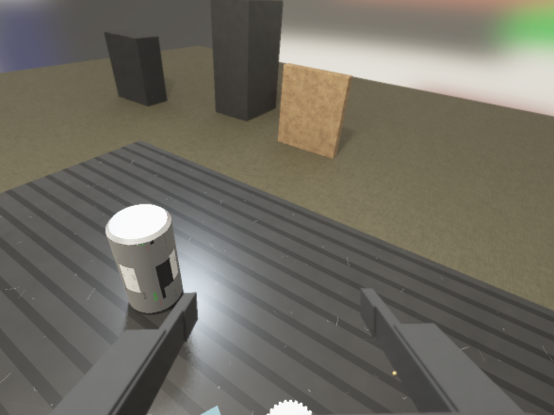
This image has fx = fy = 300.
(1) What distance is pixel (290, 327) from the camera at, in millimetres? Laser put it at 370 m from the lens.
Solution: 370 m can't be right. It looks like about 370mm.
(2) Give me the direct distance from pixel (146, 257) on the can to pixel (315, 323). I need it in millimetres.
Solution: ~214mm.
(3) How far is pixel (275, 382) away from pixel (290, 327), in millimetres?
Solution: ~65mm.
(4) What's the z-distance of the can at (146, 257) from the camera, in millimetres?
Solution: ~314mm.
